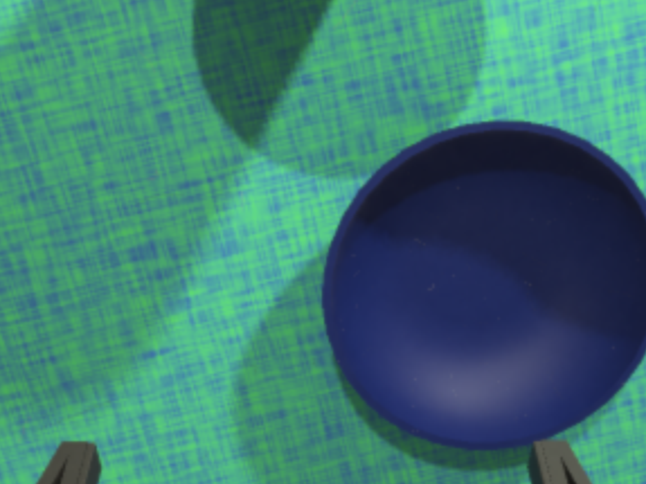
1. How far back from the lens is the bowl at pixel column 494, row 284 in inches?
12
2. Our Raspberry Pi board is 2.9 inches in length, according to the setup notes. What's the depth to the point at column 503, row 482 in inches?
13.2
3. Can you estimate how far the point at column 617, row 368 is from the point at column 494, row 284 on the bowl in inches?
2
